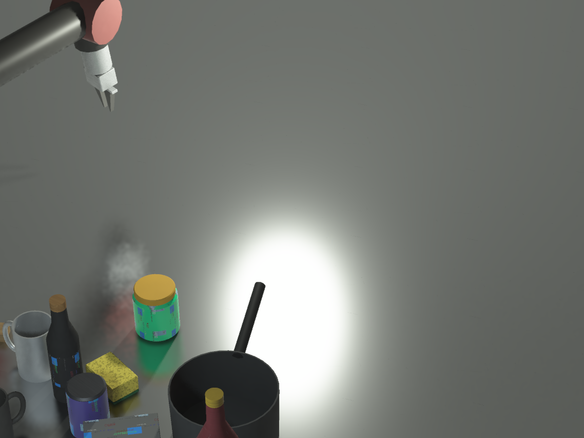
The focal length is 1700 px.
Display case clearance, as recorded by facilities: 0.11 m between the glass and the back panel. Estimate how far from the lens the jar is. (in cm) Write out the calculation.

Actual size ~ 8.6 cm
Edges: (133, 309), (178, 306)
Size in the image = sqrt((178 - 133)**2 + (309 - 306)**2) = 45 px
Depth = focal length * actual size / size in the image = 1700 * 8.6 / 45 = 324.9 cm
